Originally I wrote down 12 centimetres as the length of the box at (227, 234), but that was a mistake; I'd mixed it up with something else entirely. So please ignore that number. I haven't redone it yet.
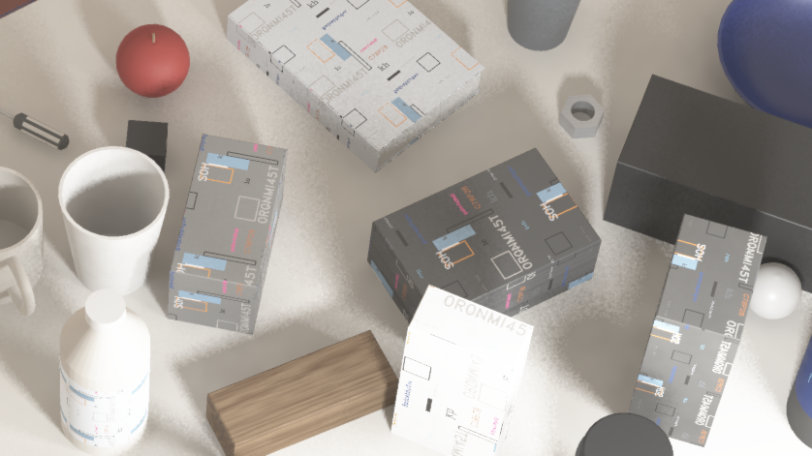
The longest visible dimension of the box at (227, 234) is 15 centimetres.
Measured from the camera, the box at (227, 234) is 256 centimetres away.
